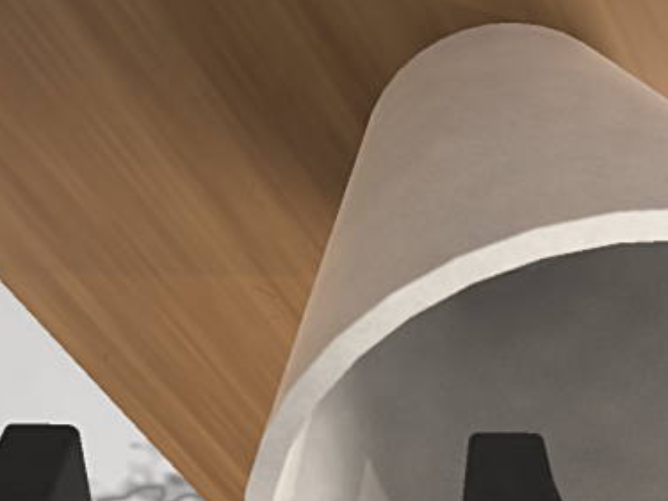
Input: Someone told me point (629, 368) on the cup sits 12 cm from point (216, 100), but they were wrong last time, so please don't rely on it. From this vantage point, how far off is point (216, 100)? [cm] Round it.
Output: 19
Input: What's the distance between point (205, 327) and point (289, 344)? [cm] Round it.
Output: 2
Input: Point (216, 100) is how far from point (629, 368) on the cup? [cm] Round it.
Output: 10
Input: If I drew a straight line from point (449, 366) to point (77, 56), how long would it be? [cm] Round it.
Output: 9
